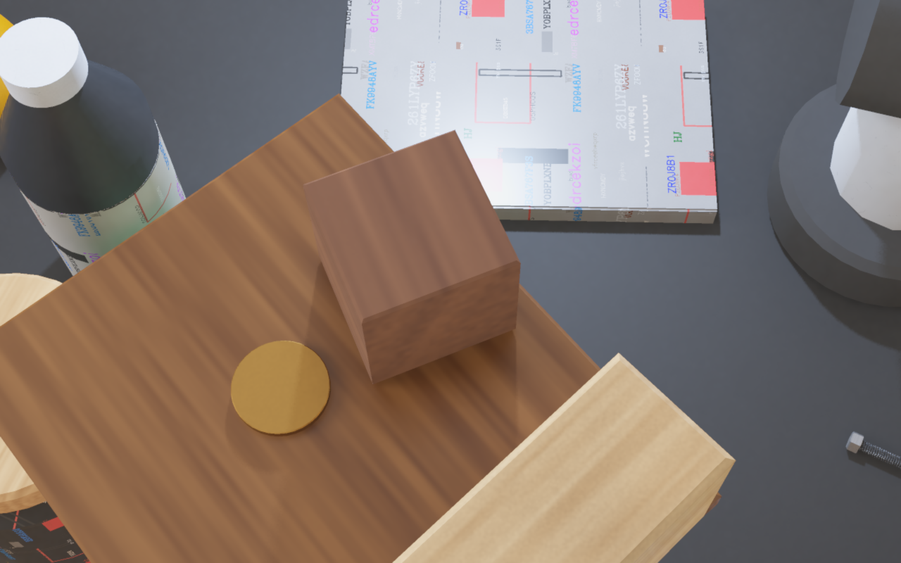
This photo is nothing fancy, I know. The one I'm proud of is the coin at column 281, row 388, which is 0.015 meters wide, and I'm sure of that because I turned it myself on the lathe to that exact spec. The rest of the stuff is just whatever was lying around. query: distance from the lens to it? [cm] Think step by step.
Physical size = 1.5 cm (from the question)
Edge pixels: (231, 388), (330, 388)
Size in pixels = 330 - 231 = 99 px
Focal length ≈ 1340 px
Distance from the camera = focal length · physical size / size in pixels = 1340 · 1.5 / 99 = 20.3 cm
